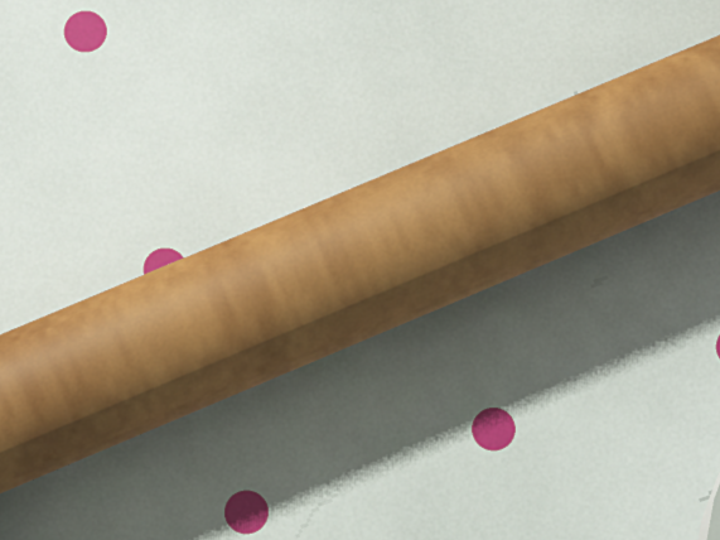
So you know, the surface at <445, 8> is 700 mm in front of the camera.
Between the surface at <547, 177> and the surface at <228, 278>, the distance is 55 mm.
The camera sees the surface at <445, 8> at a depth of 700 mm.
